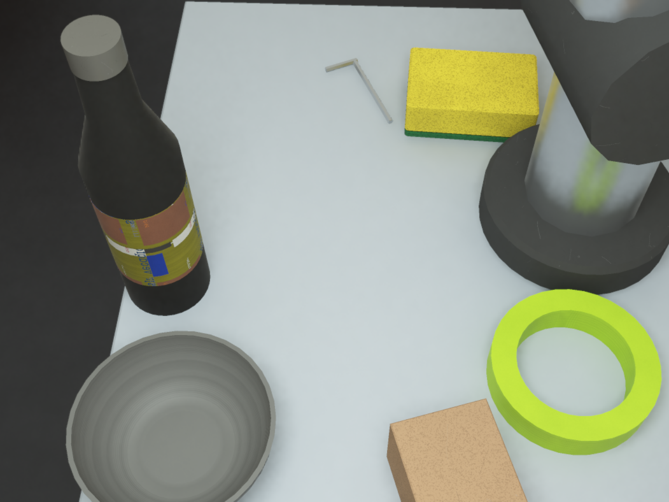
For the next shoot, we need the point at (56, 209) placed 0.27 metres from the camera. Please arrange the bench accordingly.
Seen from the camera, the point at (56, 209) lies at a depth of 1.554 metres.
